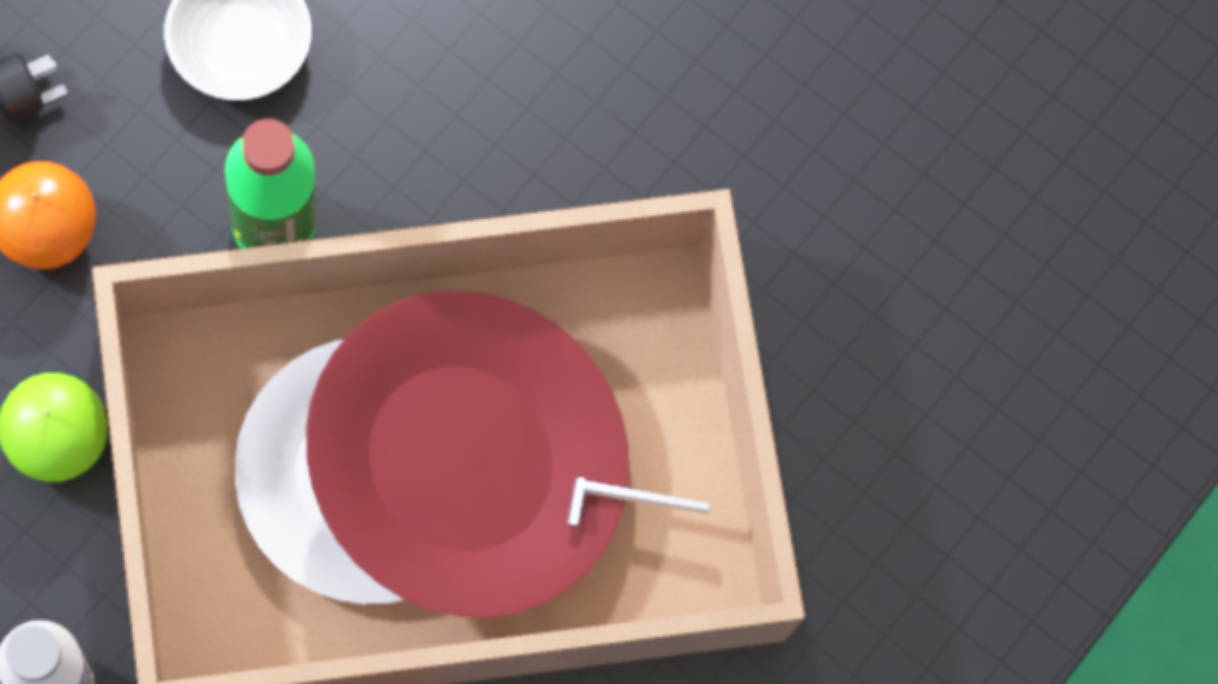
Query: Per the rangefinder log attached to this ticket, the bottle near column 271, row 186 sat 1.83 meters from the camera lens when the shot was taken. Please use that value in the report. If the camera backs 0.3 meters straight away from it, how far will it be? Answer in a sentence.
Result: That comes to 2.13 meters.
